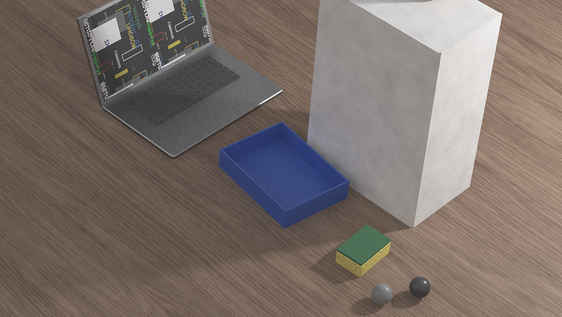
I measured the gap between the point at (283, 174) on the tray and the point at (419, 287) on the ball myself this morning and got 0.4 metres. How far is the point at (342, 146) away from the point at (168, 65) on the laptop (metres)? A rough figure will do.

about 0.5 metres

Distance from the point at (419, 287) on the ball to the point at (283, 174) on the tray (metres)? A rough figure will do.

0.4 metres

